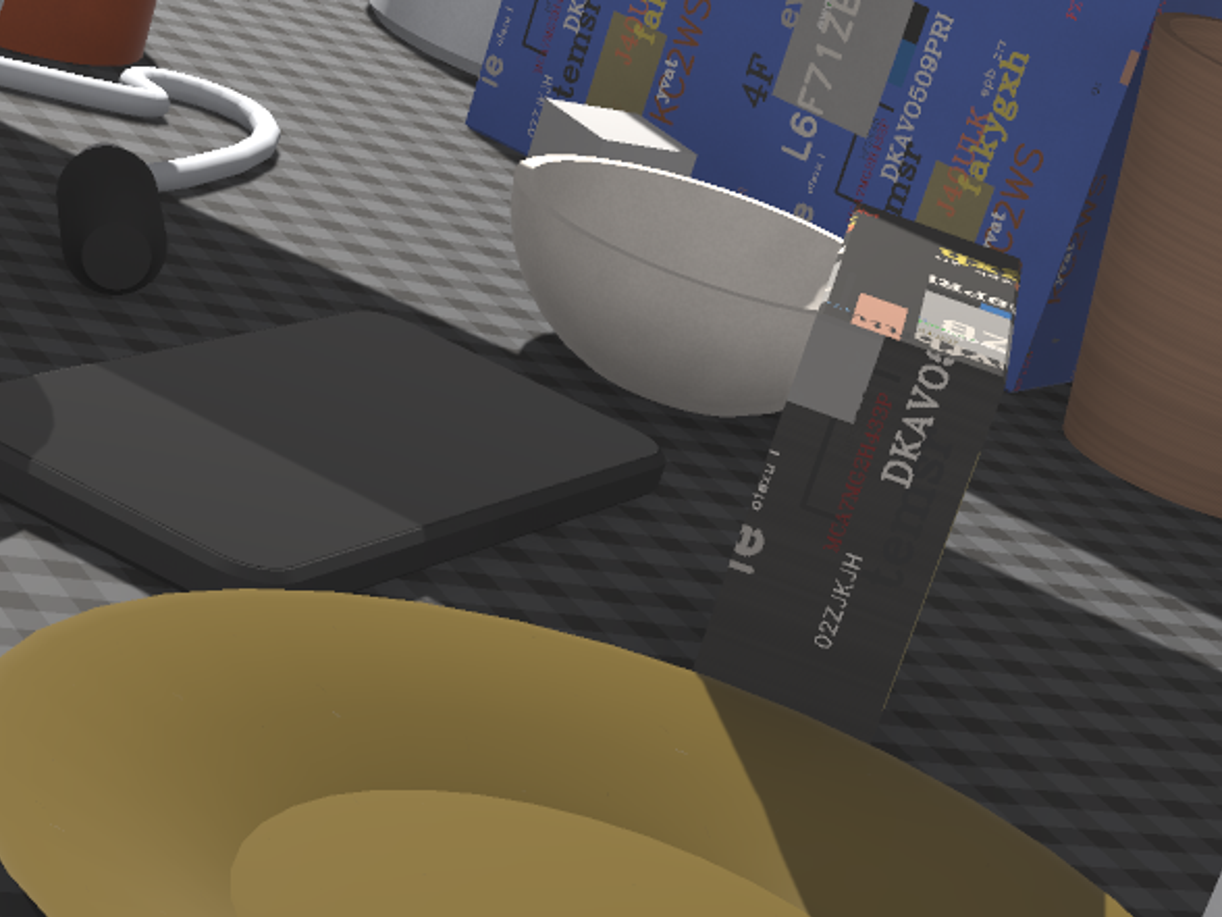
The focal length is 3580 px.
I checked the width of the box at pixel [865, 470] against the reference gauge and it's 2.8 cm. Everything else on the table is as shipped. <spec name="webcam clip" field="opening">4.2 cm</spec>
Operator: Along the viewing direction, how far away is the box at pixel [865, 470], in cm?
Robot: 50.8 cm
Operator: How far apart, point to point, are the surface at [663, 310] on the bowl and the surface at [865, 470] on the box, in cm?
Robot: 16.7 cm
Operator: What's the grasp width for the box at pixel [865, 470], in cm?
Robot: 2.8 cm
